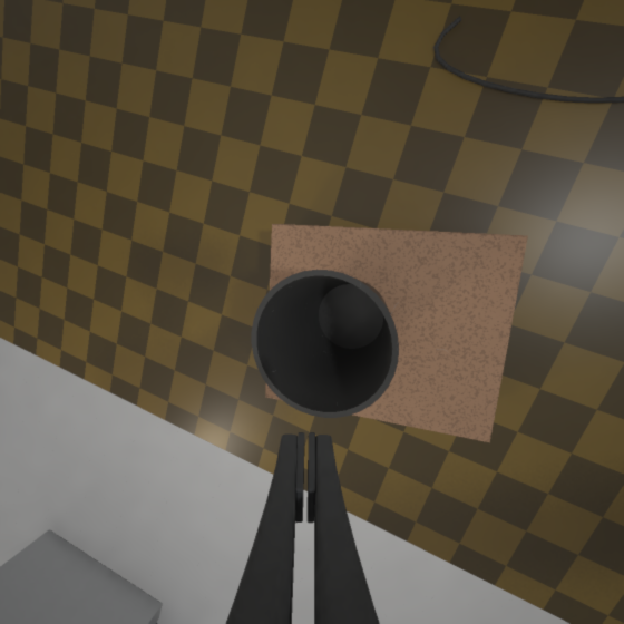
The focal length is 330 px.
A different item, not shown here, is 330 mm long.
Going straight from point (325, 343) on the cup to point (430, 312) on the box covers 75 mm.
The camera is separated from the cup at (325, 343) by 241 mm.
